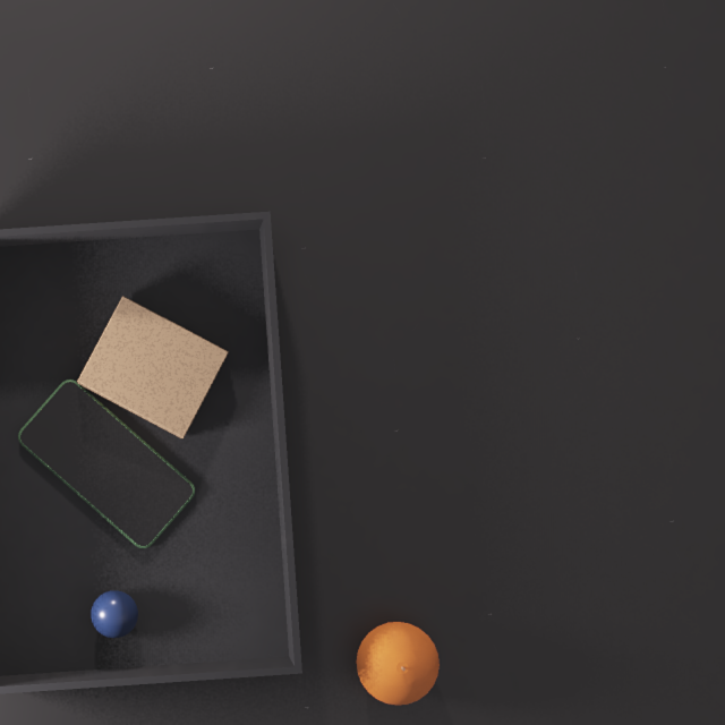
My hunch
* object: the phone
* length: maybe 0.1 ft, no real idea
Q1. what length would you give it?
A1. Roughly 0.5 ft

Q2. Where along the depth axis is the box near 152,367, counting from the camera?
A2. Roughly 5 ft

